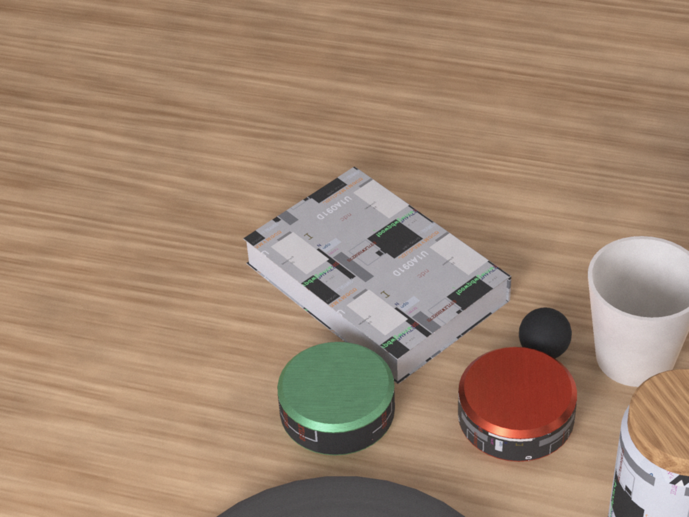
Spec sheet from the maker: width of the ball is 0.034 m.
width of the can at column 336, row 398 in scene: 0.073 m
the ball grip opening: 0.034 m
